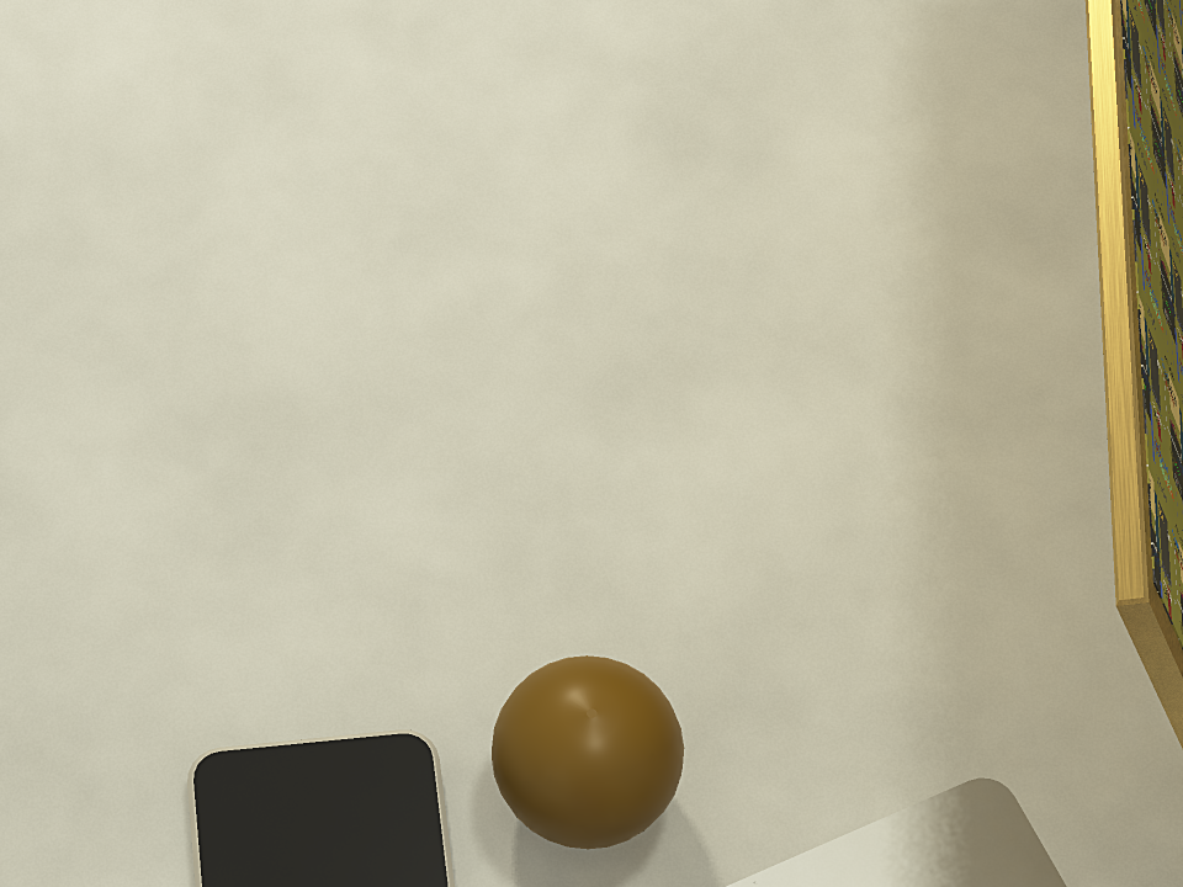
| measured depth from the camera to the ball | 38.2 inches. |
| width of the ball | 2.2 inches. |
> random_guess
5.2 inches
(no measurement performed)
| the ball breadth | 2.2 inches. |
